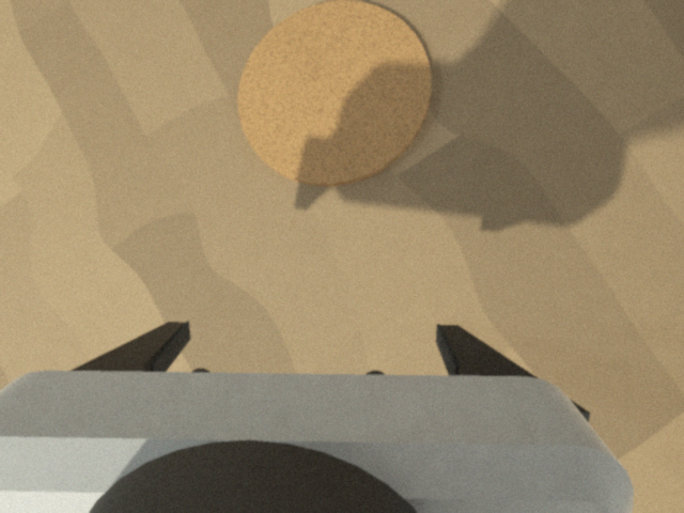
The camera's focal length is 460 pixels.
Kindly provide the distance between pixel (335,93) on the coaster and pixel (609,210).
5.2 inches
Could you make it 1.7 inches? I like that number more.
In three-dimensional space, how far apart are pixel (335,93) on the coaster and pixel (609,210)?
5.2 inches
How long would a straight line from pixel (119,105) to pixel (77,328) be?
4.6 inches
